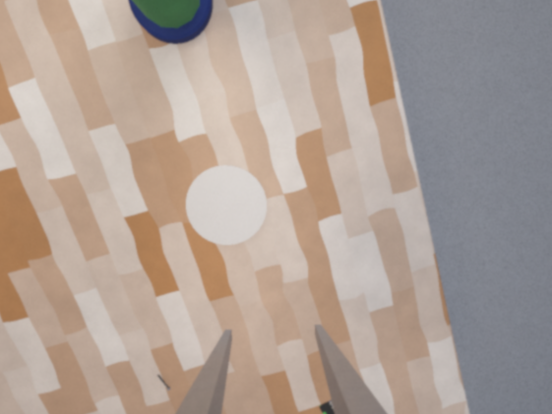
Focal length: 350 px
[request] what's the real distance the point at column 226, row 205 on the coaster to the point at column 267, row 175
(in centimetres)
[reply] Approximately 6.3 centimetres.
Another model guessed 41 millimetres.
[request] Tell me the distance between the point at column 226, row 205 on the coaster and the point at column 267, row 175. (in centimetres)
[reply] About 6.3 centimetres apart.
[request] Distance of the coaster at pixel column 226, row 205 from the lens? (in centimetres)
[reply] 43.9 centimetres or so.
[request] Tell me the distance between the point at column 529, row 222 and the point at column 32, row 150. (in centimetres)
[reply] Around 159.8 centimetres, point to point.
